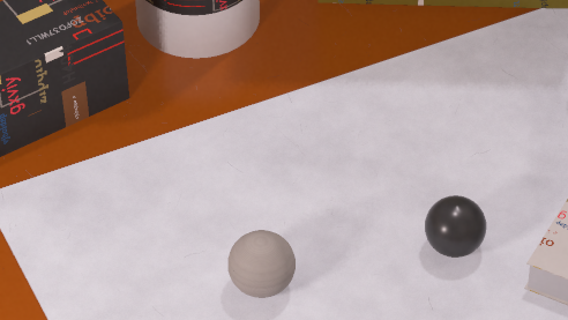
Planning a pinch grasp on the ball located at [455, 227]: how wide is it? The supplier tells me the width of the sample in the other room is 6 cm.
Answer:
Roughly 4 cm
